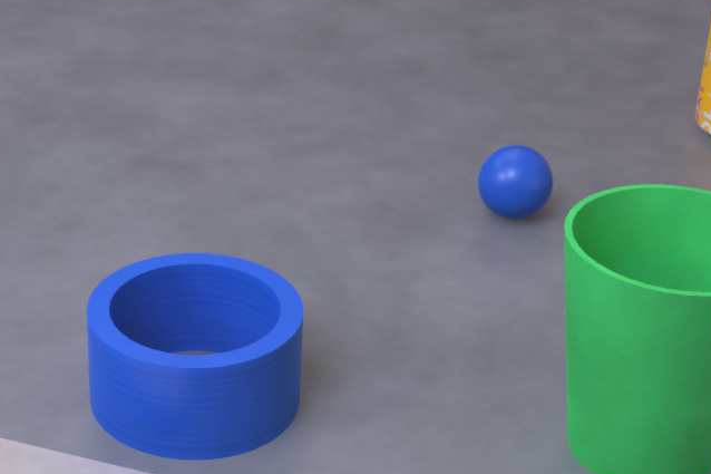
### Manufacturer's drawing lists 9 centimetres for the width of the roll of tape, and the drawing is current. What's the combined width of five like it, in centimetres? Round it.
45 centimetres

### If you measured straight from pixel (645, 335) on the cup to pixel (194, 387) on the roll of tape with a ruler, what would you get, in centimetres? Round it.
18 centimetres

